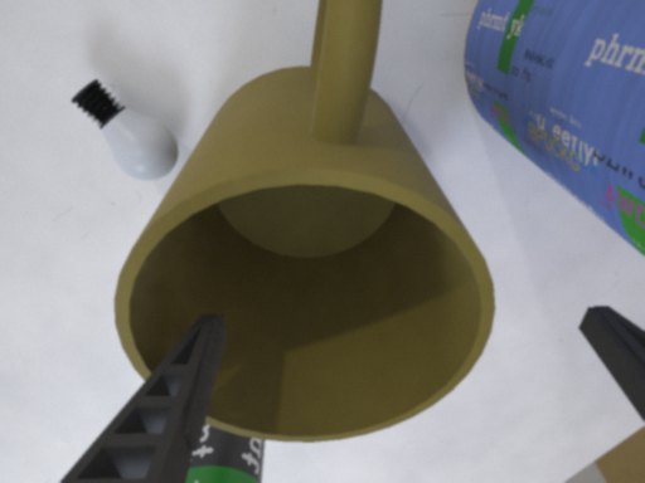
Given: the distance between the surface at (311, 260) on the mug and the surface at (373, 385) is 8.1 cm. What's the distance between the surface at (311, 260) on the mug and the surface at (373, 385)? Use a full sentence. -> In the real scene, the surface at (311, 260) on the mug and the surface at (373, 385) are separated by 8.1 cm, point to point.
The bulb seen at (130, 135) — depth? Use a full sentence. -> The bulb seen at (130, 135) has a depth from the camera of 15.1 cm.
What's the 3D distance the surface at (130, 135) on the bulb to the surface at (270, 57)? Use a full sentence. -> The Euclidean distance from the surface at (130, 135) on the bulb to the surface at (270, 57) measures 6.1 cm.
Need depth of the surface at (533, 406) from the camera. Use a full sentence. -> The camera sees the surface at (533, 406) at a depth of 29.2 cm.
